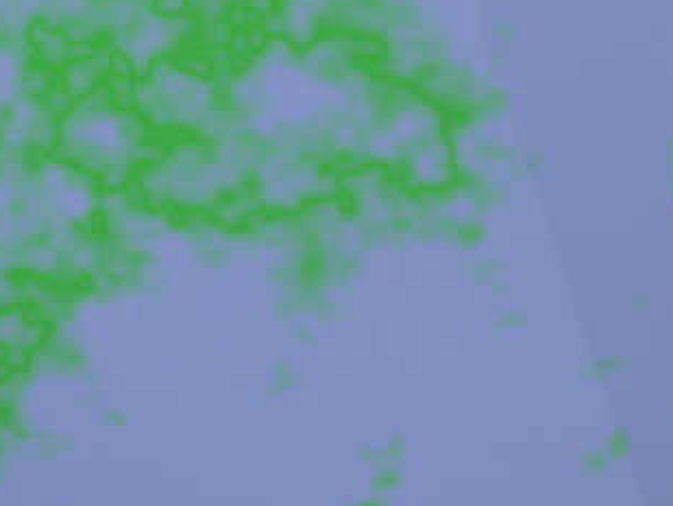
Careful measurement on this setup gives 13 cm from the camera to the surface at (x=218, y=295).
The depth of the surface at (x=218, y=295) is 13 cm.
